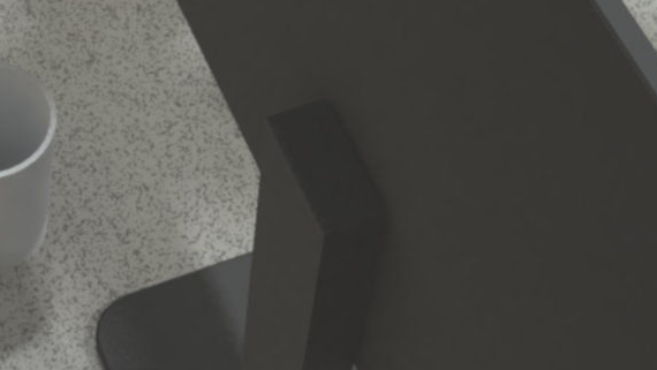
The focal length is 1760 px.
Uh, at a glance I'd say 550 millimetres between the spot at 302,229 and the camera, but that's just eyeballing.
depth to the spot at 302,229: 673 millimetres
